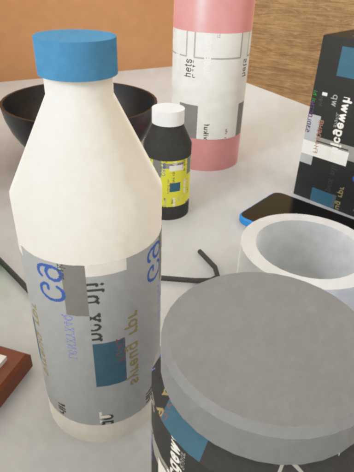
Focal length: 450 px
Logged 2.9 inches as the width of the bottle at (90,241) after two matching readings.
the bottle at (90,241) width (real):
2.9 inches.
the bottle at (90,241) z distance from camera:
8.1 inches.
